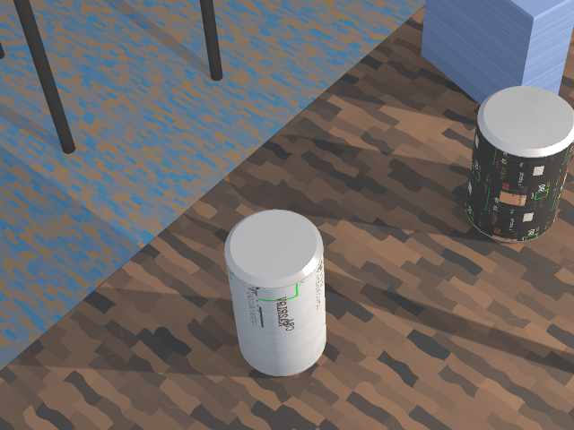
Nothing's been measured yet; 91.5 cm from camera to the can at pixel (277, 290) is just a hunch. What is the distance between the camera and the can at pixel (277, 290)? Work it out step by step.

True size: about 6.4 cm
Endpoints: (231, 294), (324, 291)
Apparent size = sqrt((324 - 231)^2 + (294 - 291)^2) = 93 px
Focal length: about 990 px
Distance from the camera = focal length * true size / apparent size = 990 * 6.4 / 93 = 68.1 cm
